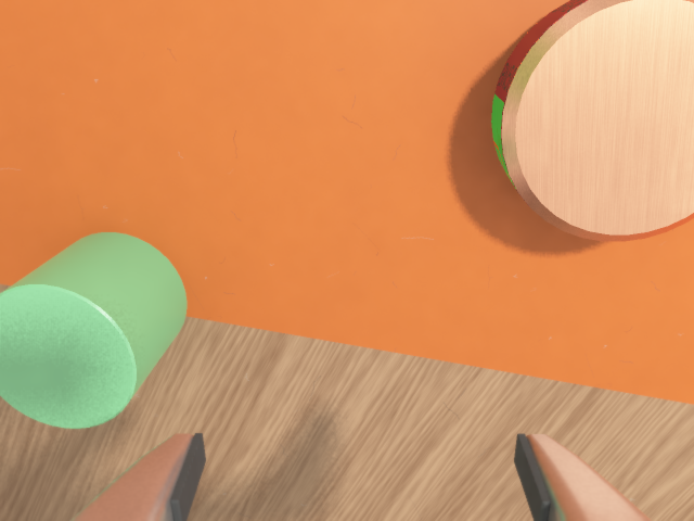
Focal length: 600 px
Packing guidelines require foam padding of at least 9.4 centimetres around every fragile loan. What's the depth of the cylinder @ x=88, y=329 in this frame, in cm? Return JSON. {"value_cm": 22.1}
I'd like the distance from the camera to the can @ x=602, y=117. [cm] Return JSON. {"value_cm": 19.9}
